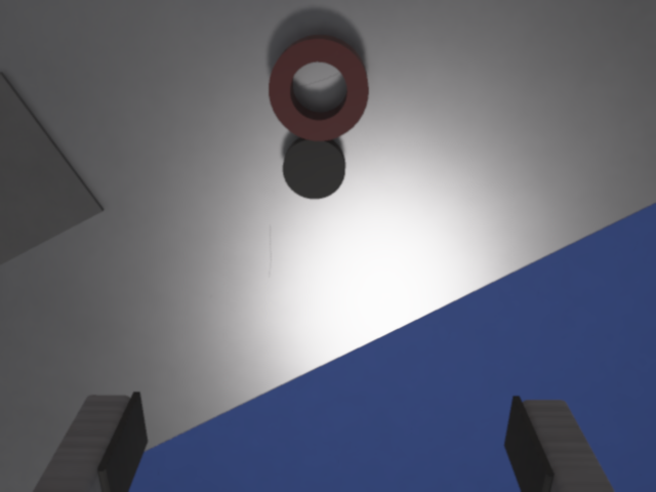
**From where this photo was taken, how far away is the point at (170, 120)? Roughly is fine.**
approximately 0.35 m

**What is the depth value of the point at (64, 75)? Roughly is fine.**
approximately 0.34 m

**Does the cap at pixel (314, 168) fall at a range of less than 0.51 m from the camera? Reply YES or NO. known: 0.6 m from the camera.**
NO

